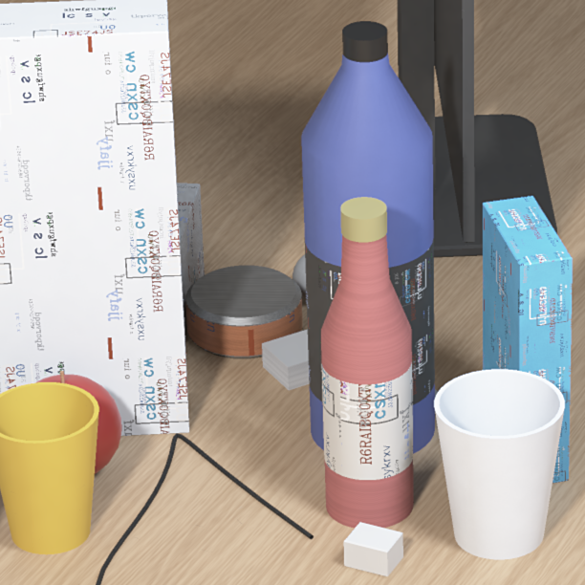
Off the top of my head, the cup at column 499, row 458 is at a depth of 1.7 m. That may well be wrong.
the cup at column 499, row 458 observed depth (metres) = 2.23
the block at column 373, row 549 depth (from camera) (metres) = 2.26
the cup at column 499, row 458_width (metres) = 0.08
